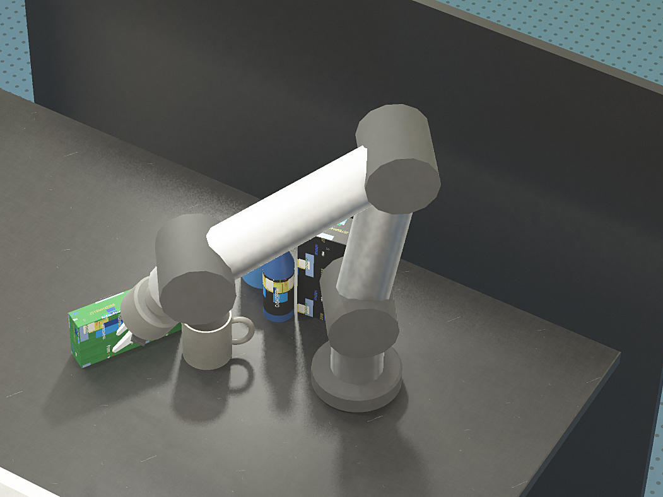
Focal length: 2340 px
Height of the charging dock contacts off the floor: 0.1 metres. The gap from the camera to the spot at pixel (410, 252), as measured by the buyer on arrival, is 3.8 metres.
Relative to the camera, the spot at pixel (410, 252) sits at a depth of 3.8 metres.
